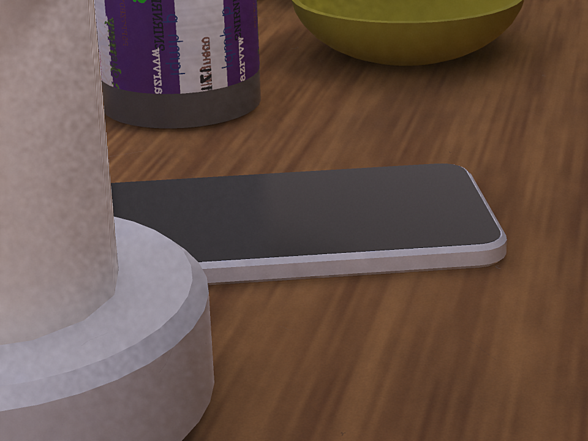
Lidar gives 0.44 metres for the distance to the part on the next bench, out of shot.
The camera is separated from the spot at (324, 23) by 0.61 metres.
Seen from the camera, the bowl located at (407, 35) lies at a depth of 0.59 metres.
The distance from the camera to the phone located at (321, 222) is 0.44 metres.
